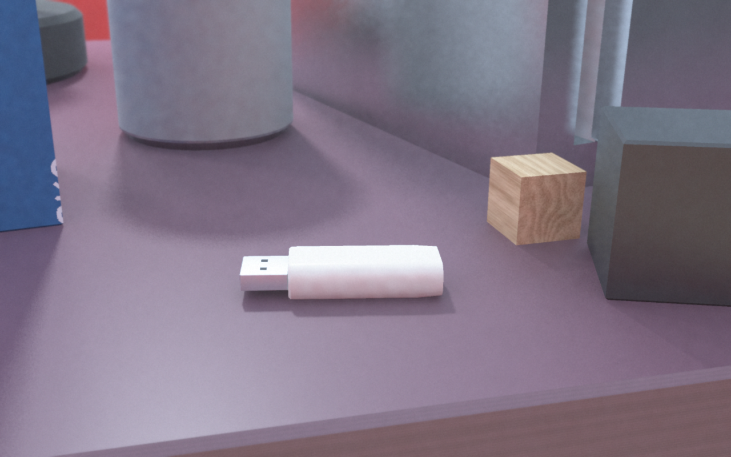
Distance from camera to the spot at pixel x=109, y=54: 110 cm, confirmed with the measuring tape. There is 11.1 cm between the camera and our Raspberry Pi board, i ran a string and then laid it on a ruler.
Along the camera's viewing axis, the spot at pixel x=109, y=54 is 110 cm out.
